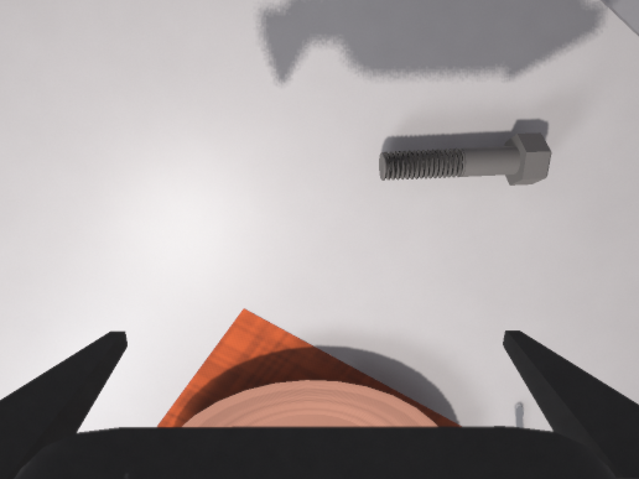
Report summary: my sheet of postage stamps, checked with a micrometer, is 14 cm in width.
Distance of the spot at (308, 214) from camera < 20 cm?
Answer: Nope
